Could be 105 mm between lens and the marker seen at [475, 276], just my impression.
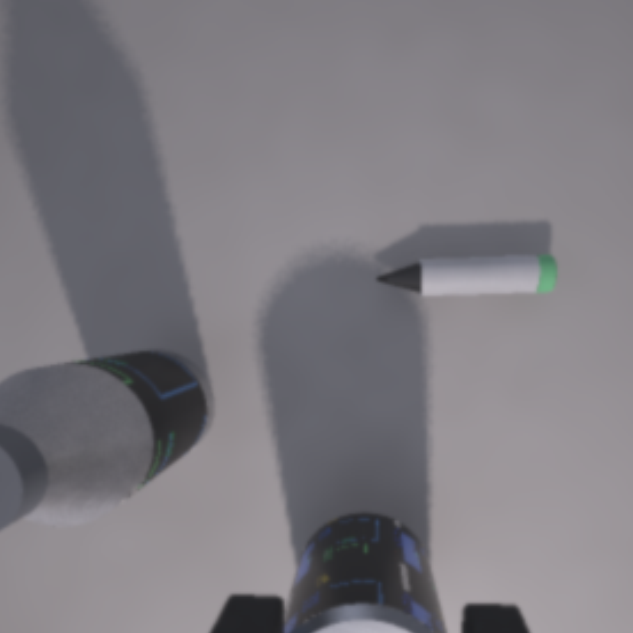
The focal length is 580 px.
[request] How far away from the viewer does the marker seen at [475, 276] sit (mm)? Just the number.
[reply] 281
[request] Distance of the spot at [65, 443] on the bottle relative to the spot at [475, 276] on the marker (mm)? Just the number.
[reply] 192
